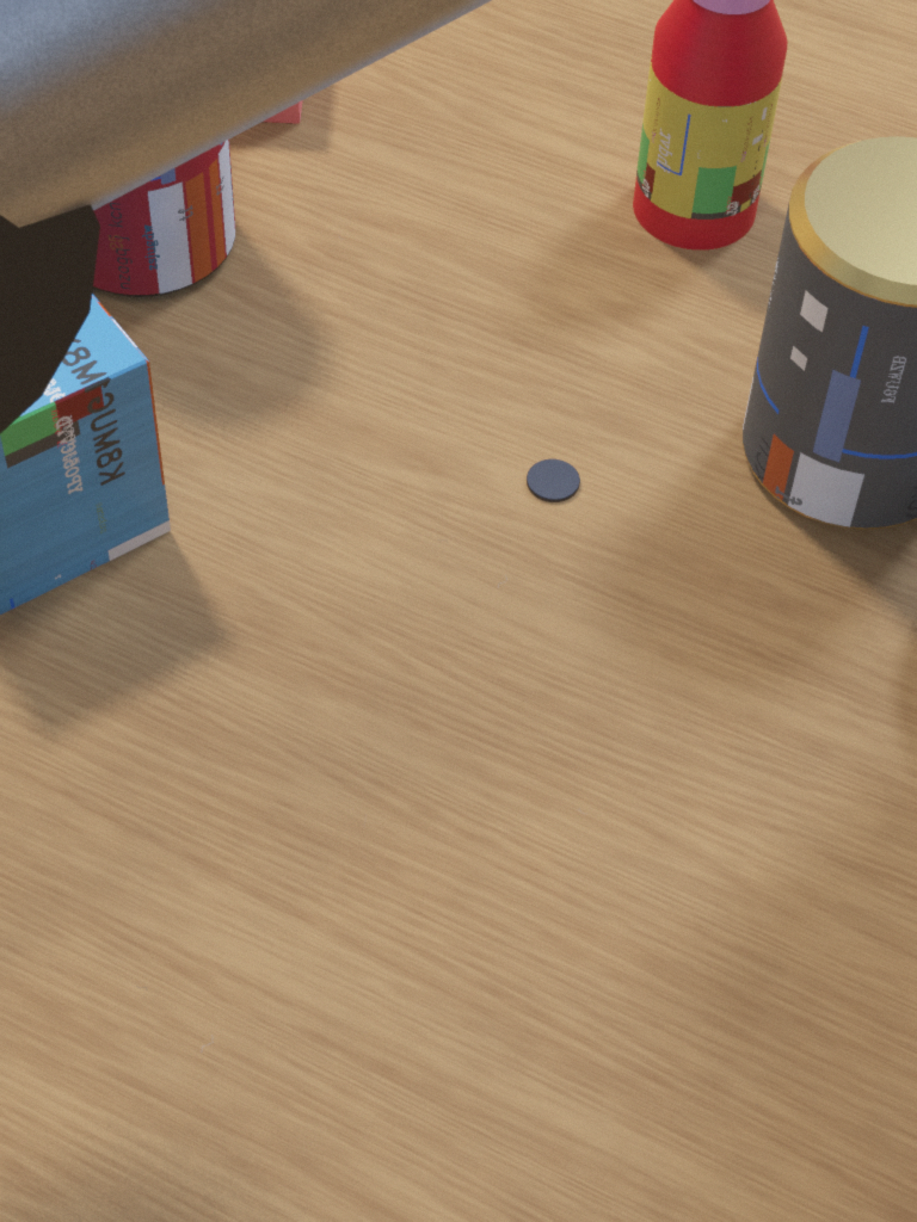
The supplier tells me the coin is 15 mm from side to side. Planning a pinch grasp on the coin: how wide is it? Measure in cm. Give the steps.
Real span = 1.5 cm (from the question)
No estimate is needed, so the answer is 1.5 cm.
